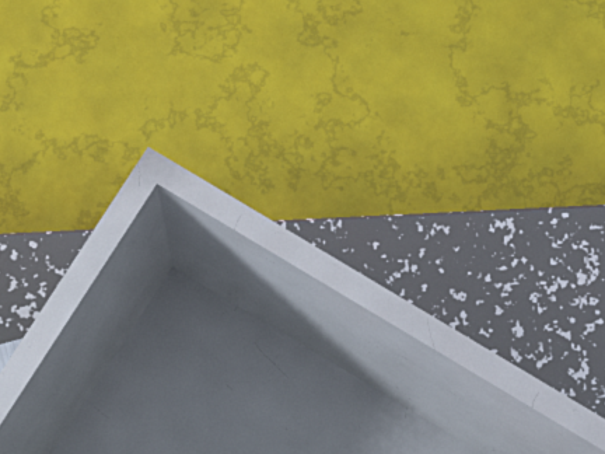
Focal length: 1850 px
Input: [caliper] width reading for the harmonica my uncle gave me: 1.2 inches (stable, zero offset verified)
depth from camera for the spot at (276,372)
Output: 40.7 inches
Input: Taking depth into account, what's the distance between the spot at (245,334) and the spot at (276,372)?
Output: 1.1 inches
